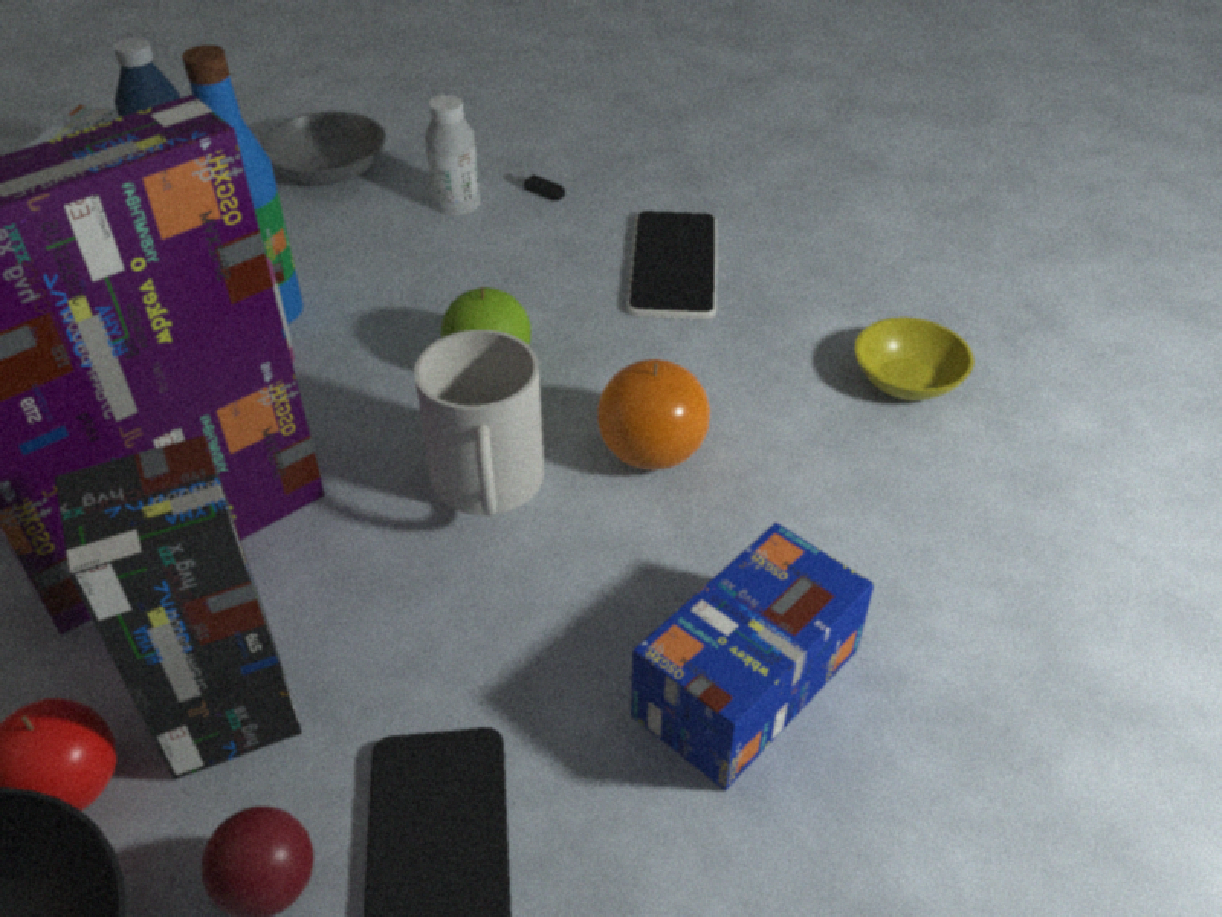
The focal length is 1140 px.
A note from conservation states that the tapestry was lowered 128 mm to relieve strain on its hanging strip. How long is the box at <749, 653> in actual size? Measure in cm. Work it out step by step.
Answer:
Distance from the camera: about 68.3 cm
Opposite edges: (662, 738), (831, 558)
Size in the image = sqrt((831 - 662)^2 + (738 - 558)^2) = 247 px
True size = distance from the camera * size in the image / focal length = 68.3 * 247 / 1140 = 14.8 cm
